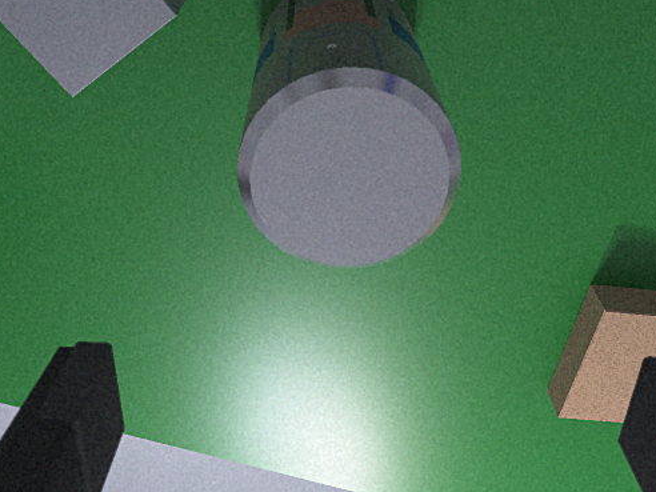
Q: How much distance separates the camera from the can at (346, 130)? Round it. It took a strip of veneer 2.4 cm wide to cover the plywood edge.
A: 20 cm
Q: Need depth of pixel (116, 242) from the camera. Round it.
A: 36 cm
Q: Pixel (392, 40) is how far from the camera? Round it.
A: 22 cm
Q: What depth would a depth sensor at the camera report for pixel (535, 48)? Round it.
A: 31 cm
